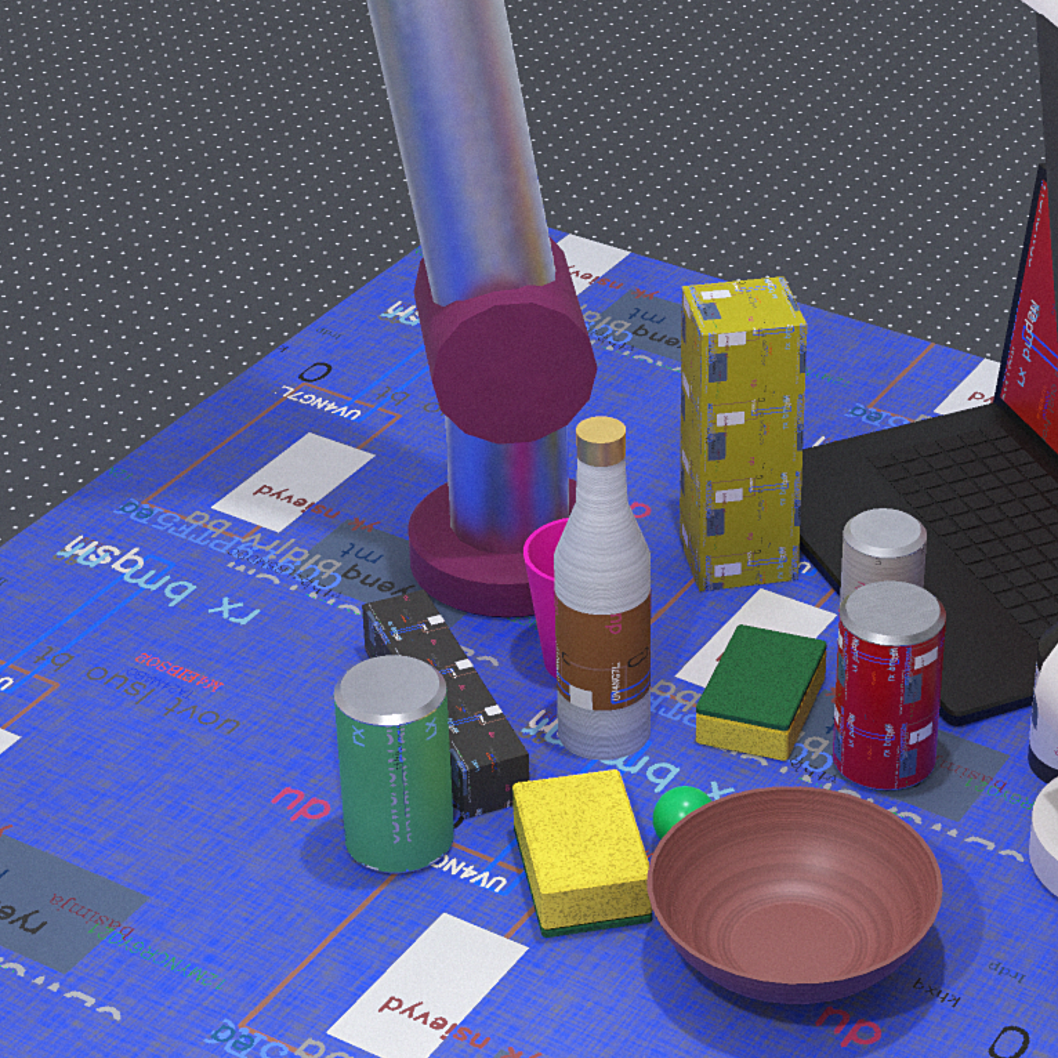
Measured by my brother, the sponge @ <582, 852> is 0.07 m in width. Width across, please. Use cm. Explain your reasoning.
Actual size ≈ 7.0 cm (from the question)
So the width is 7.0 cm.
